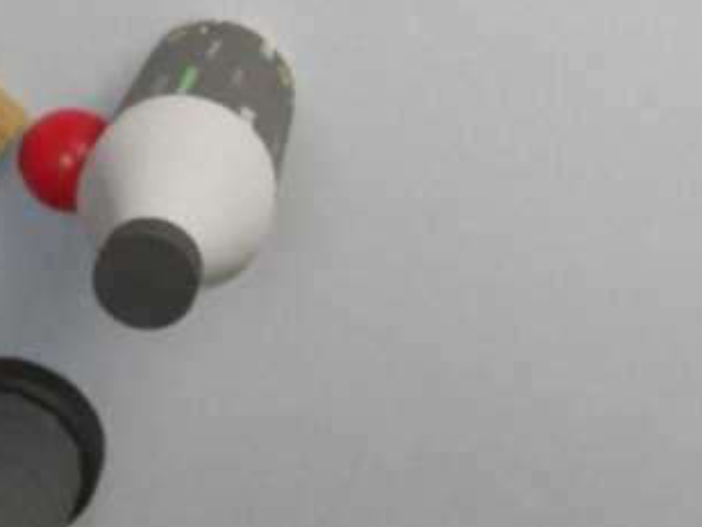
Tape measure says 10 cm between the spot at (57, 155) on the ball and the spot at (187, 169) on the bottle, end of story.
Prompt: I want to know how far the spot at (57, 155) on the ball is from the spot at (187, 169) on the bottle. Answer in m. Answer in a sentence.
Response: Taking depth into account, the spot at (57, 155) on the ball and the spot at (187, 169) on the bottle are 0.1 m apart.

